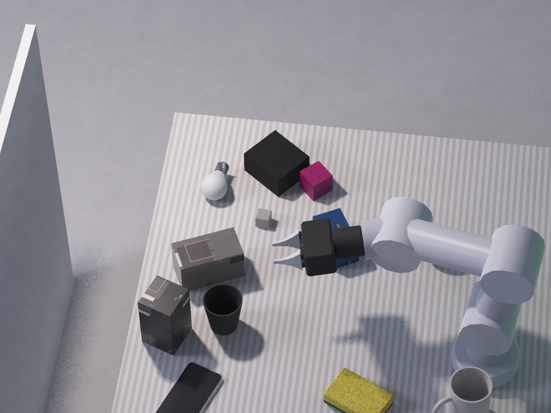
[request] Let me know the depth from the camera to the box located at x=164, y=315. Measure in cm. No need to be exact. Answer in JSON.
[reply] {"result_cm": 361}
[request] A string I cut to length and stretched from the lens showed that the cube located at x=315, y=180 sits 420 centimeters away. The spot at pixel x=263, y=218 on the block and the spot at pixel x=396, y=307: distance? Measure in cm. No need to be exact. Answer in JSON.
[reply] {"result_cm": 34}
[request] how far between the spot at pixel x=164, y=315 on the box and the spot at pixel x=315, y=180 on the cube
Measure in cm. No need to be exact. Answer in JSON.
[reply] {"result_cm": 51}
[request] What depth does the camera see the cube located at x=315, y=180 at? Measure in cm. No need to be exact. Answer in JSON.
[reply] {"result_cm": 420}
